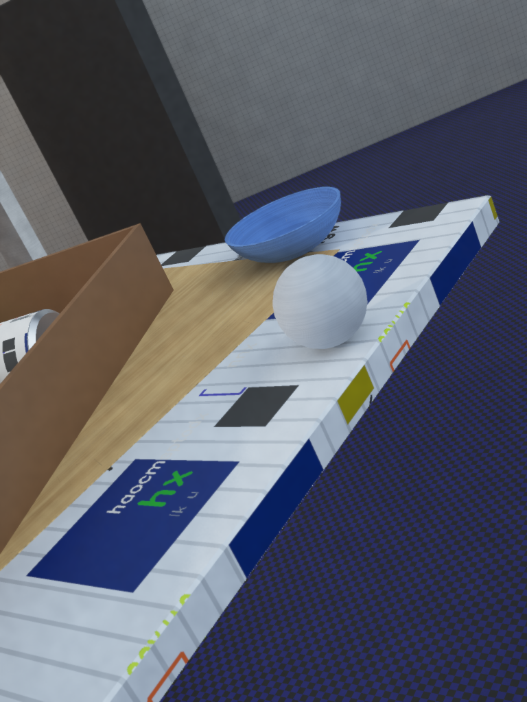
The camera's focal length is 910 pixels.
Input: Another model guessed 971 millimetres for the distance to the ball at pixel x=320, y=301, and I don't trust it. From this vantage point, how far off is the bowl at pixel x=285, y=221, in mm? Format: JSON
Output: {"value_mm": 898}
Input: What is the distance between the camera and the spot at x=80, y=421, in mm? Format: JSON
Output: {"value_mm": 701}
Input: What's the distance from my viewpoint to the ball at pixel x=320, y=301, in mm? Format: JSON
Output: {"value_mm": 609}
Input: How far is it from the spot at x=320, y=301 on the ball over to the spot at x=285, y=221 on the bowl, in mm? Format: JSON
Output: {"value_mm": 304}
